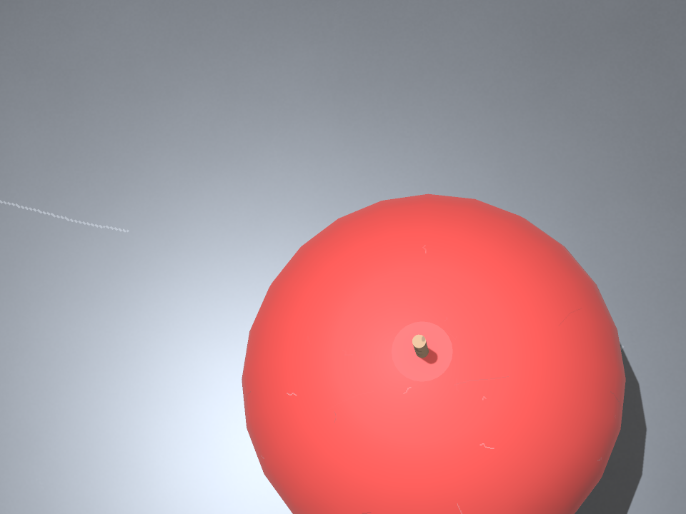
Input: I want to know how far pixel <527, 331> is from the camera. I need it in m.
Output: 0.284 metres or so.
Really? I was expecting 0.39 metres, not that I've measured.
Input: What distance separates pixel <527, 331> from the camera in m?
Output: 0.284 metres, roughly.
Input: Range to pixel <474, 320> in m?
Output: Depth: 0.283 metres.
